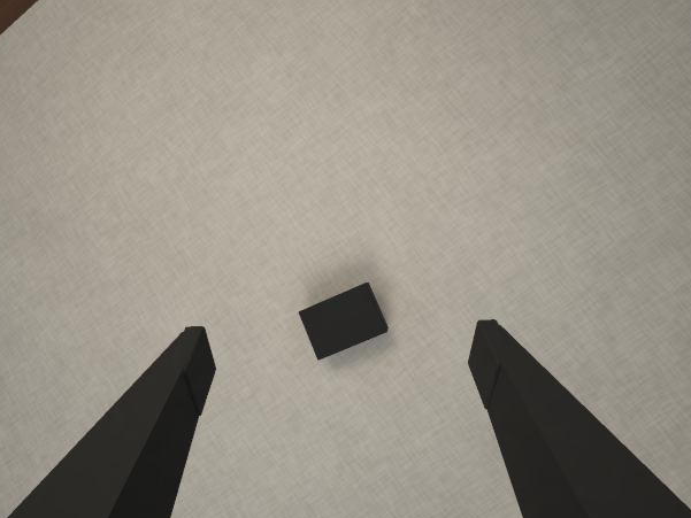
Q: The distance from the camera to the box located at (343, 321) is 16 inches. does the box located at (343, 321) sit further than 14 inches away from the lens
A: Yes
